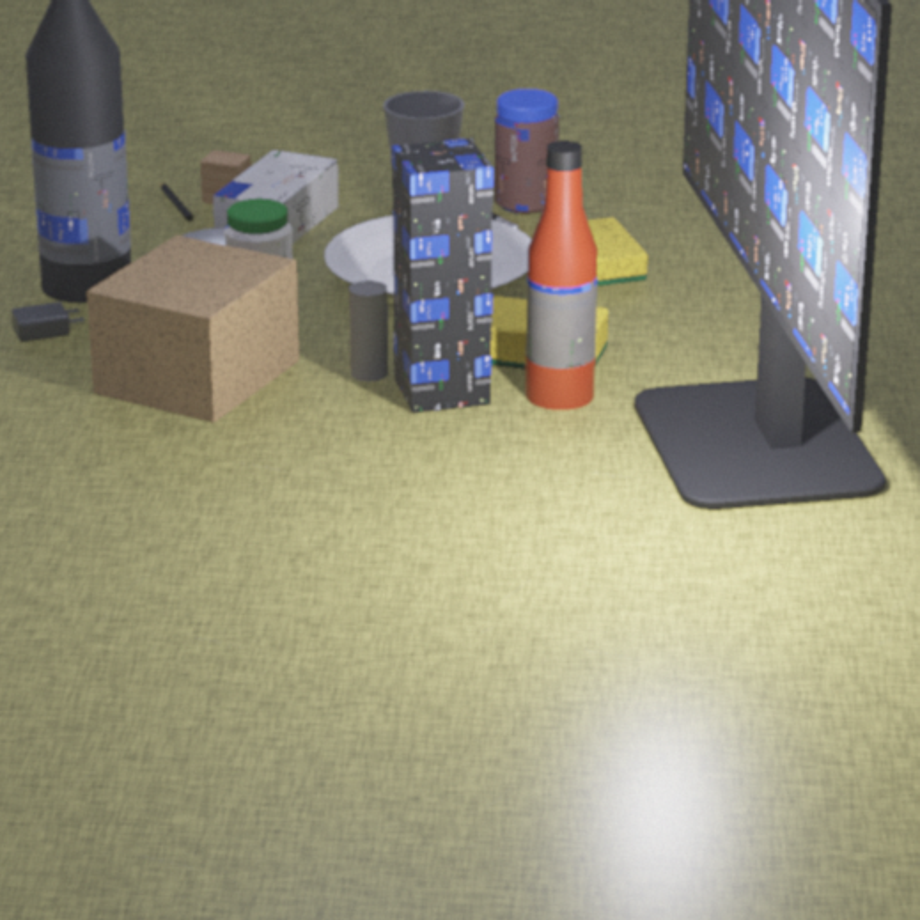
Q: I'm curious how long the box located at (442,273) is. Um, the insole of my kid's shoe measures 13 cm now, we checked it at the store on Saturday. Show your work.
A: Distance from the camera ≈ 259.4 cm
Opposite edges: (442, 142), (442, 410)
Size in pixels = 410 - 142 = 268 px
Focal length ≈ 3030 px
True size = distance from the camera * size in pixels / focal length = 259.4 * 268 / 3030 = 22.9 cm
